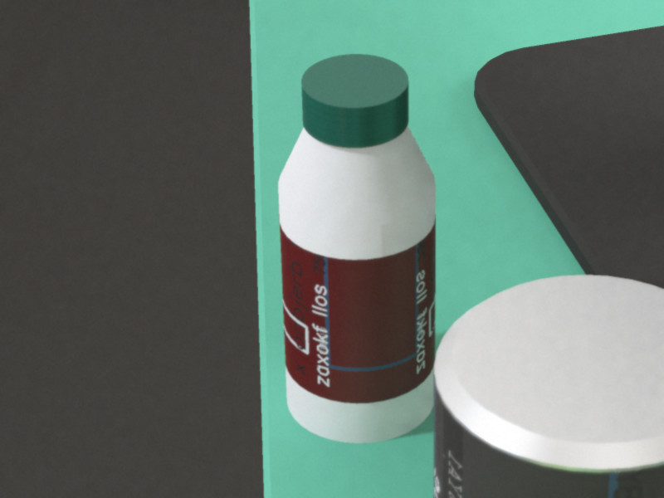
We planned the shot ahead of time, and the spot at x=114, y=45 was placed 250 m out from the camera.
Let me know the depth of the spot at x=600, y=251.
Approximately 76.8 centimetres.
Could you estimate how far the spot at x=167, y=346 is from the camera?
Approximately 209 centimetres.
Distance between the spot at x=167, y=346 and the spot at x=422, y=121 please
Approximately 125.3 centimetres.
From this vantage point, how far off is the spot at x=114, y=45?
That 250 m doesn't fit this picture. I'd estimate 254.3 centimetres.
